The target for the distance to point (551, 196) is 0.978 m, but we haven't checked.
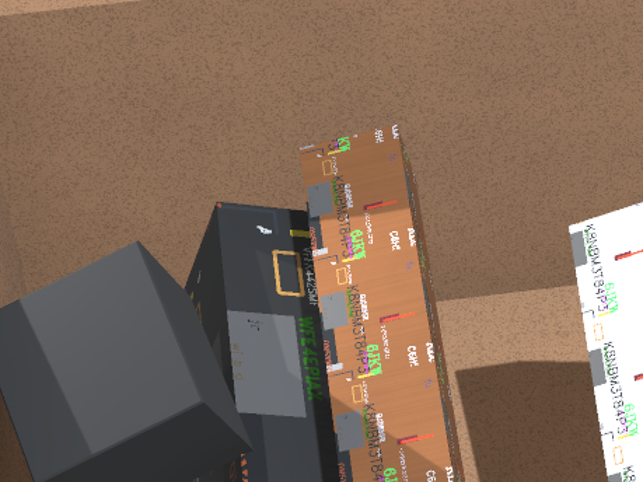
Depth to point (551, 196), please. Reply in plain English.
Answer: The depth is 1.091 m.
